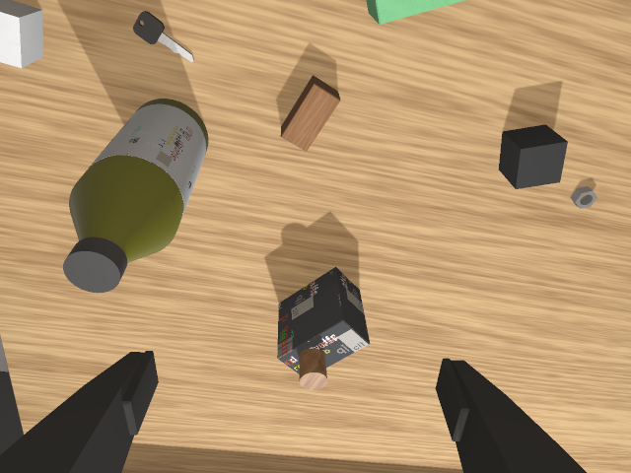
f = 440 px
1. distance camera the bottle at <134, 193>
About 0.268 m.
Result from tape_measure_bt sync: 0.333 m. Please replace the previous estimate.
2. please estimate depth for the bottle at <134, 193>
The stated value is 0.333 m.
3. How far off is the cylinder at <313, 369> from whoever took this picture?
The depth is 0.534 m.
